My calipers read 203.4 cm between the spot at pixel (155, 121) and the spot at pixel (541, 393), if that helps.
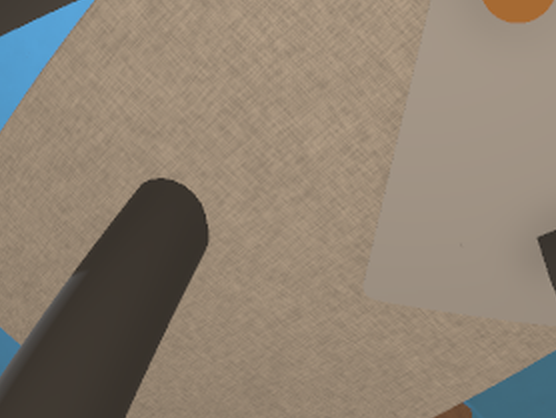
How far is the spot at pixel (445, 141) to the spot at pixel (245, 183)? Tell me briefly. It comes to 18.1 cm.
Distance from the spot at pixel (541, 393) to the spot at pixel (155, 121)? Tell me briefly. 203.4 cm, going by the figure you gave.
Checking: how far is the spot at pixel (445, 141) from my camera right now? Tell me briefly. 46.3 cm from the camera.
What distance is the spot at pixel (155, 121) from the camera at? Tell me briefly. That's 51.4 cm.
